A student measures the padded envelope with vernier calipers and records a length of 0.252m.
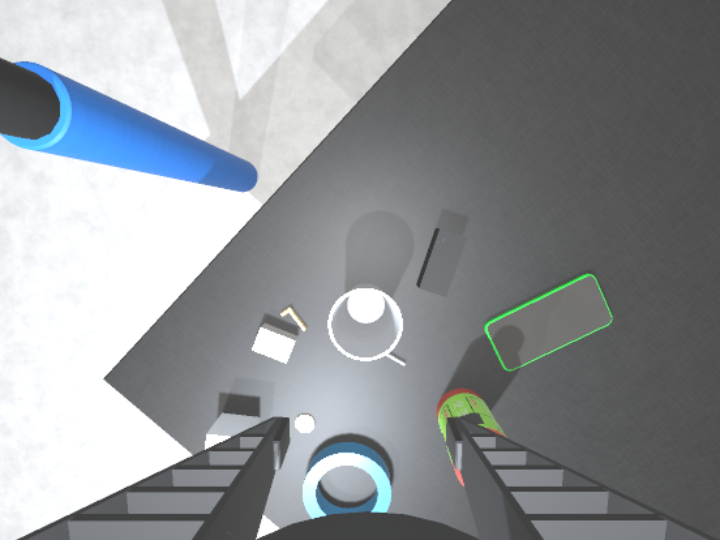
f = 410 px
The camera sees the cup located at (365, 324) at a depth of 0.478m.
